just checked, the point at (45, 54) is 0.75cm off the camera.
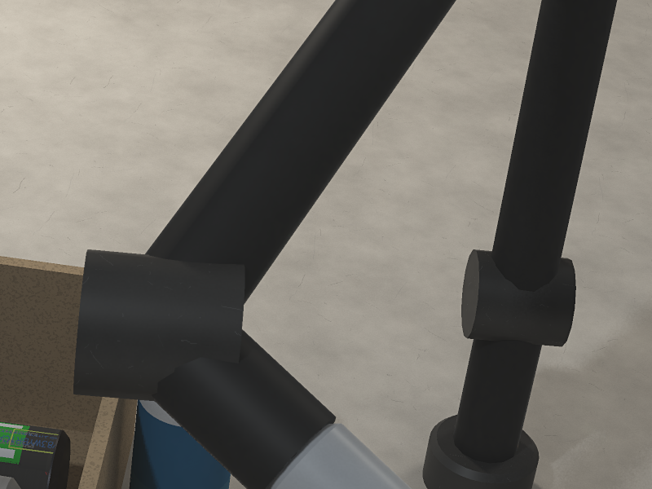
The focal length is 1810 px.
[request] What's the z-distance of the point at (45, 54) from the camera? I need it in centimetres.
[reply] 0.75cm can't be right. It looks like about 159.1cm.
